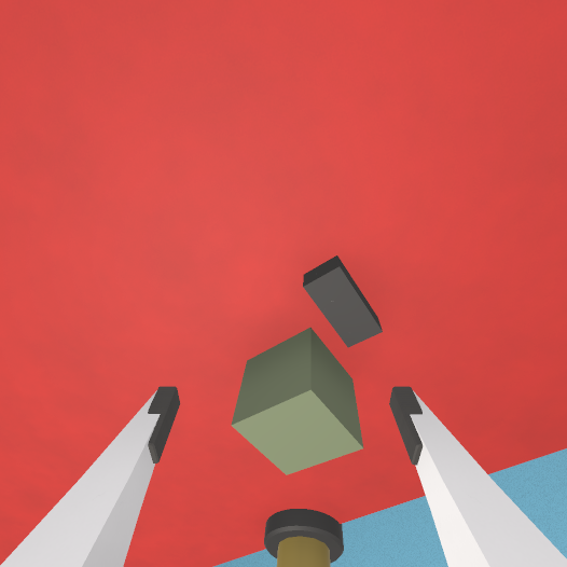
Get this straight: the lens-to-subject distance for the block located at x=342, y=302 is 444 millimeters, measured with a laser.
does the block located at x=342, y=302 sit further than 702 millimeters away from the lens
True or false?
false
